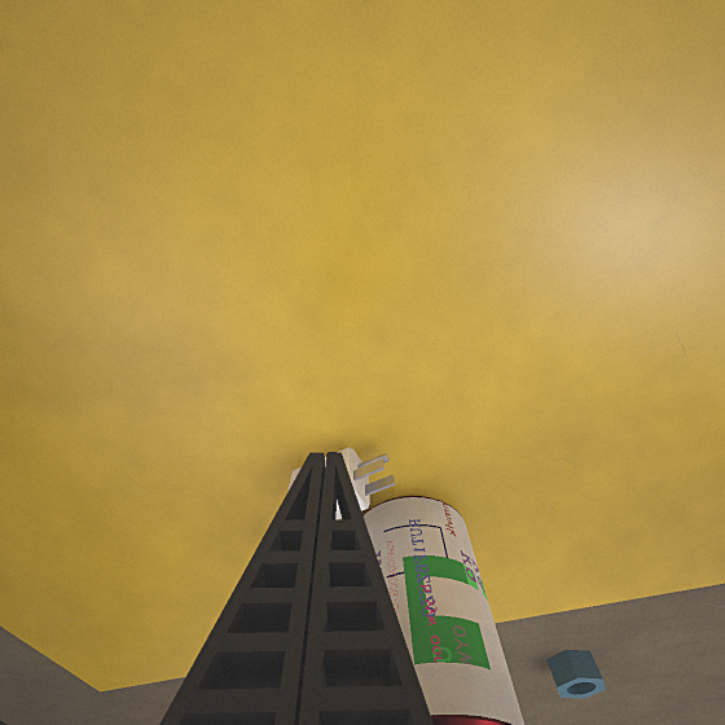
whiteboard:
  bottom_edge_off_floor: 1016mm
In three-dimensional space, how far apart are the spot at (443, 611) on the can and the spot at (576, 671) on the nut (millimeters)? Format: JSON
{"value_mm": 254}

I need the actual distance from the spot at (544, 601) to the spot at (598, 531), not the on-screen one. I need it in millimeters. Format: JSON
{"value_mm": 85}

